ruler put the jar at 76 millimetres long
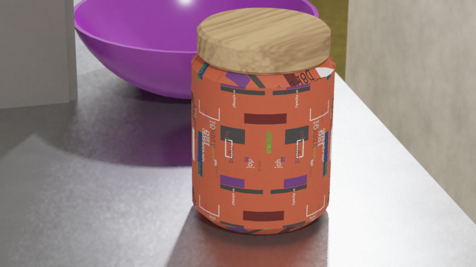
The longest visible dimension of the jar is 76 millimetres.
